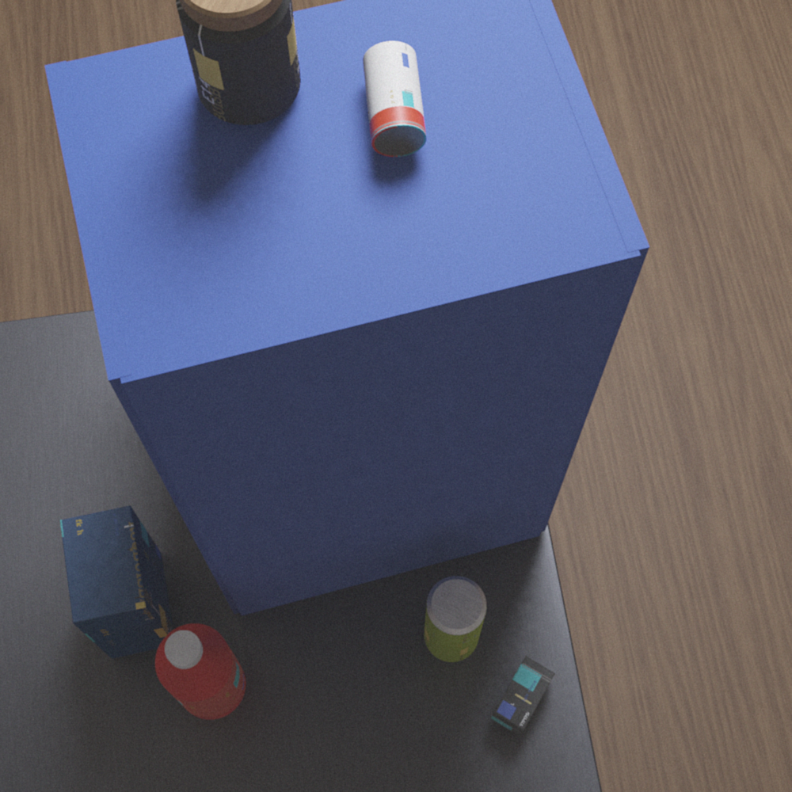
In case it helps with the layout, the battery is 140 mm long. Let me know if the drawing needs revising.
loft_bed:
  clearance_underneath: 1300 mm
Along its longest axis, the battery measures 140 mm.
